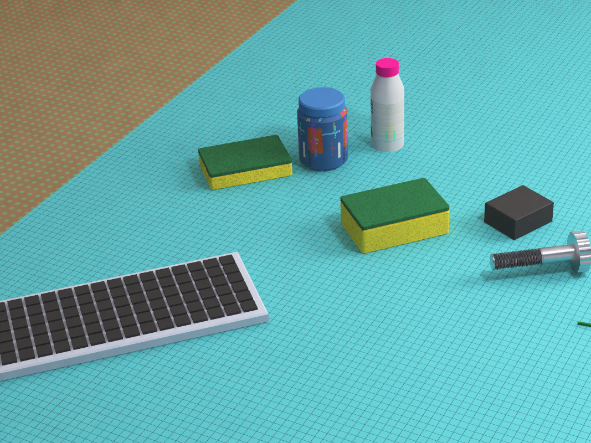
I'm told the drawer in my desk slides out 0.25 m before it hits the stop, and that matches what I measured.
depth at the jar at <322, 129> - 1.7 m
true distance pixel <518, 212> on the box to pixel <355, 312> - 0.25 m
